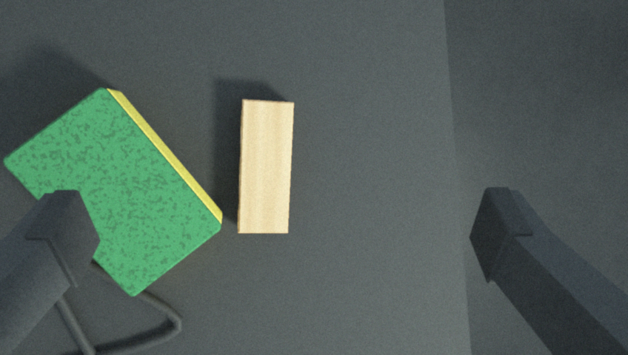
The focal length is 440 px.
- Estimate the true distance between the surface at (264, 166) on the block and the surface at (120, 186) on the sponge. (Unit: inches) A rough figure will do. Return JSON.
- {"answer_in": 3}
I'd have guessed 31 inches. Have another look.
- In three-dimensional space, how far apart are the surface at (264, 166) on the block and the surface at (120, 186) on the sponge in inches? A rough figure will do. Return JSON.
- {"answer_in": 3}
